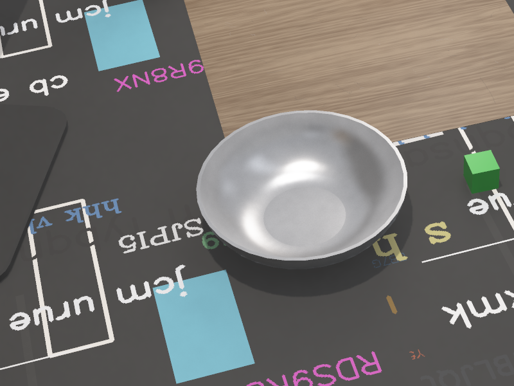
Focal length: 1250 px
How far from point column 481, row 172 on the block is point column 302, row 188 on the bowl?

15.3 cm

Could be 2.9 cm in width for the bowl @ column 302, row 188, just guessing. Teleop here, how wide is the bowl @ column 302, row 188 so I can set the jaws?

17.1 cm

